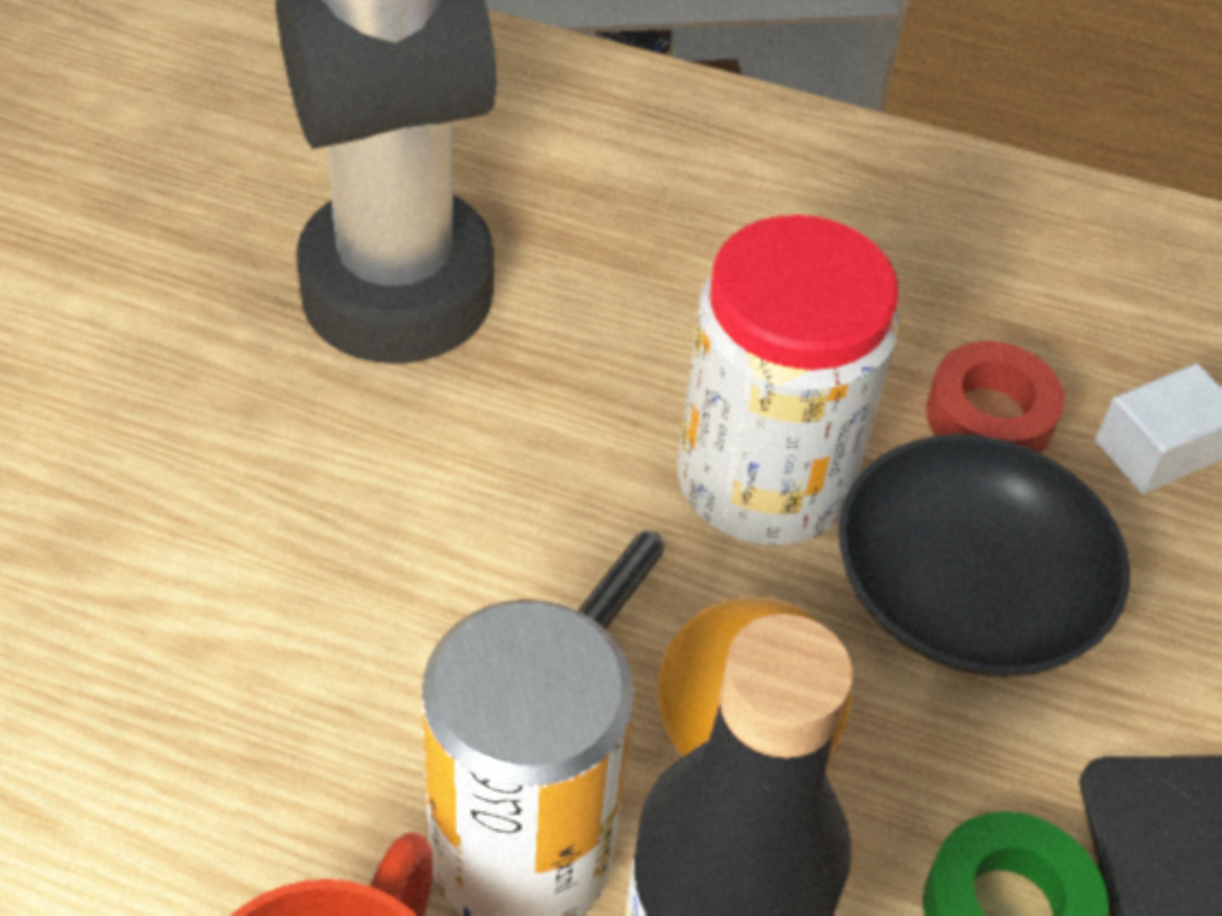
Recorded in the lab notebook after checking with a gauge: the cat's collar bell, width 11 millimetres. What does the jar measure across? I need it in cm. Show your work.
Depth ≈ 67.0 cm
Edge pixels: (694, 354), (877, 404)
Apparent span = sqrt((877 - 694)^2 + (404 - 354)^2) = 190 px
Focal length ≈ 1760 px
Real span = depth * apparent span / focal length = 67.0 * 190 / 1760 = 7.2 cm
